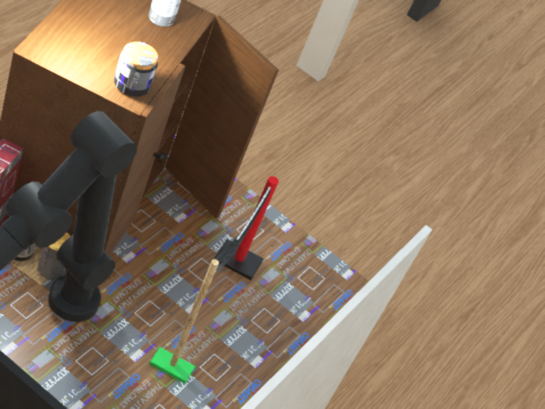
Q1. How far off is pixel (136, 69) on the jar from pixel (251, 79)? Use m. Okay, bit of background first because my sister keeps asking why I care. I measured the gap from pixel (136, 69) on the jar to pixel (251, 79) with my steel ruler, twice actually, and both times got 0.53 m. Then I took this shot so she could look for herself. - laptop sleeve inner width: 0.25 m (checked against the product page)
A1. 0.53 m

